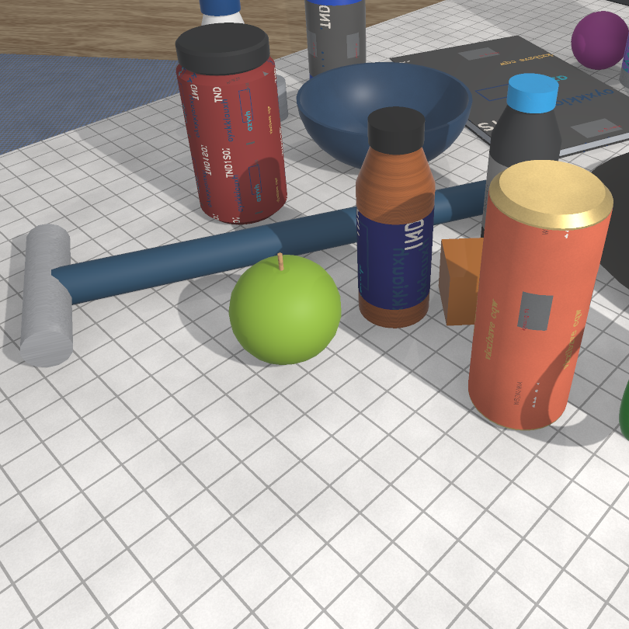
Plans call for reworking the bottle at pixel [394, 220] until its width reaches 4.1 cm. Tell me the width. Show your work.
Depth ≈ 38.6 cm
Edge pixels: (356, 217), (433, 217)
Apparent size = 433 - 356 = 77 px
Focal length ≈ 700 px
True size = depth * apparent size / focal length = 38.6 * 77 / 700 = 4.2 cm
